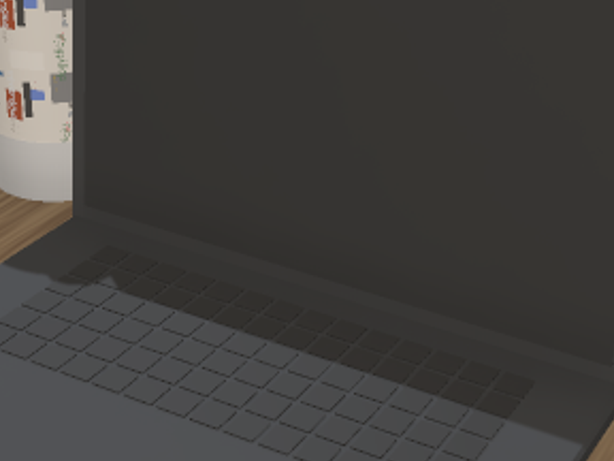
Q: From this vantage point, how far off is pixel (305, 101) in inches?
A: Looks like 30.1 inches.
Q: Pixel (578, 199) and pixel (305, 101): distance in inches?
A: approx 6.1 inches
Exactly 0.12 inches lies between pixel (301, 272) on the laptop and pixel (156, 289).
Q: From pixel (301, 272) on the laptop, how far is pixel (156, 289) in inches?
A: It looks closer to 3.1 inches, so I'd double-check that 0.12 inches.
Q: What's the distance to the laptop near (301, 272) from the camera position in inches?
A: About 31.6 inches.
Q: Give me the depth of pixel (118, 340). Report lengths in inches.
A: That's 29.9 inches.
